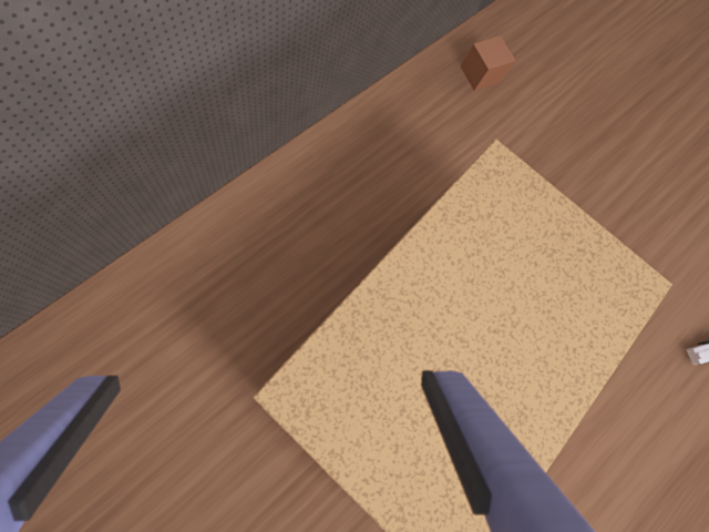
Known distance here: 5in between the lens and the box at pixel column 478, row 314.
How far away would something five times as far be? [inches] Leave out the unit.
25

